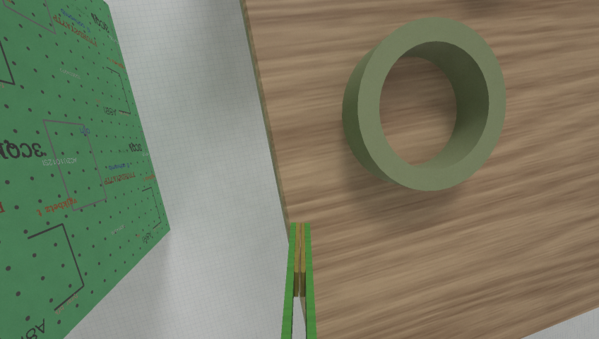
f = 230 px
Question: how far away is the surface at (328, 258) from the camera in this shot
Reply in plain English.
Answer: Around 6.4 inches.

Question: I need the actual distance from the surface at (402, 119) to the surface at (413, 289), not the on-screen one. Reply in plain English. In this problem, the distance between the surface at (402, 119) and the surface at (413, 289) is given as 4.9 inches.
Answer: That's given as 4.9 inches.

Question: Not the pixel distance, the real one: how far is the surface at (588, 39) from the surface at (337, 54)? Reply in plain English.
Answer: Straight line: 8 inches.

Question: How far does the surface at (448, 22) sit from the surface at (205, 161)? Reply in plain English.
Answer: 28.2 inches

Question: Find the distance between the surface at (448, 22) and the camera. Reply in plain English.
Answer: It's 5.1 inches away.

